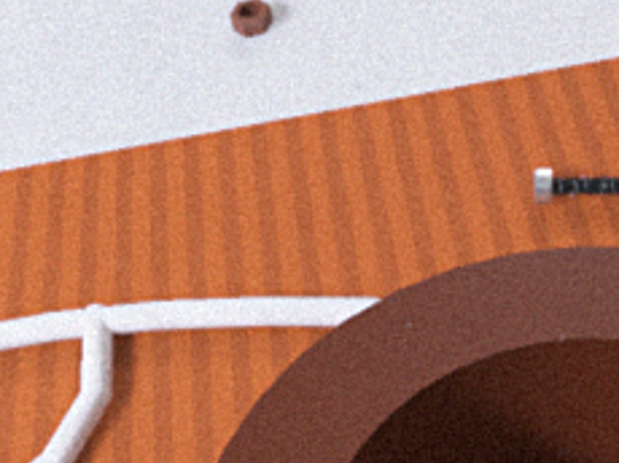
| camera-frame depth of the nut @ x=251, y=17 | 0.32 meters. |
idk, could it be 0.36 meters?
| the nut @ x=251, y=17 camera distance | 0.32 meters. |
